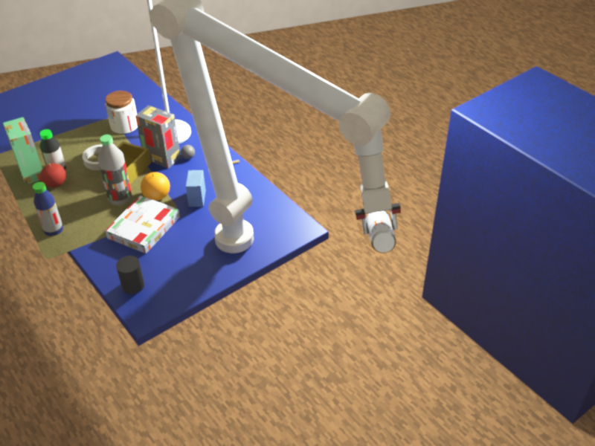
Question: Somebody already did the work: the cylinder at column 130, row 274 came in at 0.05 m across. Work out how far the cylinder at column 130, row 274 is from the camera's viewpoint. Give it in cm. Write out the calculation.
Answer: Real size ≈ 5.0 cm, as given
Edges: (119, 277), (141, 272)
Size in the image = √((141 − 119)² + (277 − 272)²) = 23 px
Focal length ≈ 730 px
Distance from the camera = focal length × real size / size in the image = 730 × 5.0 / 23 = 158.7 cm
